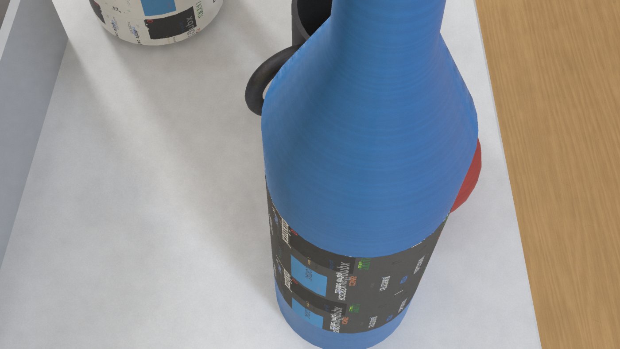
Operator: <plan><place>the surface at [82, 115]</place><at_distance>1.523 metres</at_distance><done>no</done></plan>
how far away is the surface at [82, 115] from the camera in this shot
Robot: 0.492 metres
